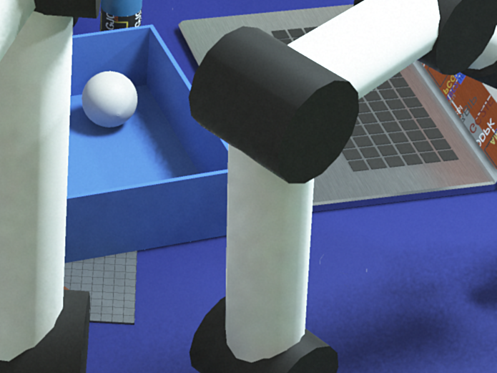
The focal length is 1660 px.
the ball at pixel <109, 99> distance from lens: 1.66 m
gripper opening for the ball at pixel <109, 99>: 0.06 m
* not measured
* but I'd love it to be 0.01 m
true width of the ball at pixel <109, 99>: 0.06 m
